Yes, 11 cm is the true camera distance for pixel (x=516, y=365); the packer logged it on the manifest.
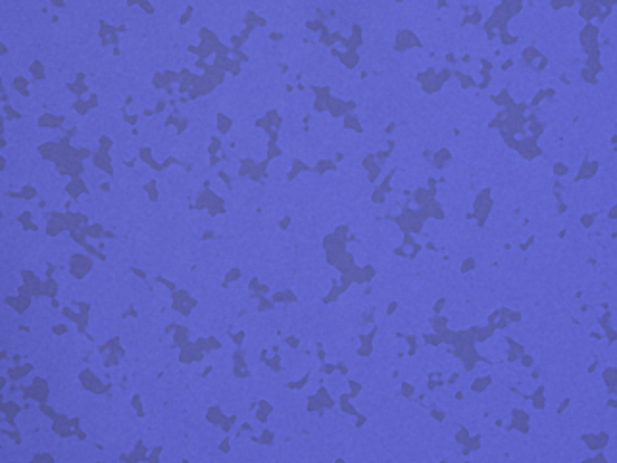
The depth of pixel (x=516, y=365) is 11 cm.
